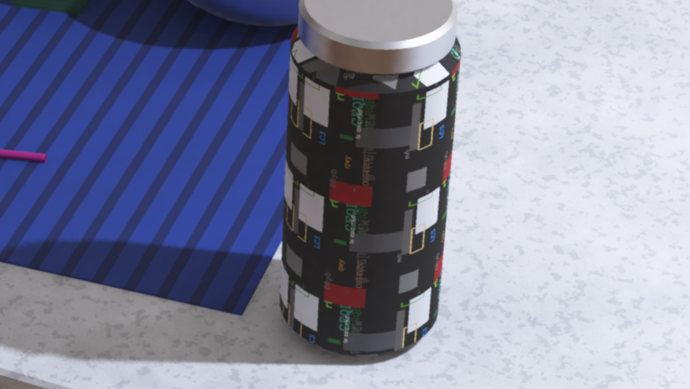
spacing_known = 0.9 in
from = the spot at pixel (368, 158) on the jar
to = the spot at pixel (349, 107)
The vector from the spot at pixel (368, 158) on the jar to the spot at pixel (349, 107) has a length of 0.9 in.
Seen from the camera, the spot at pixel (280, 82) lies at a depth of 45.5 in.
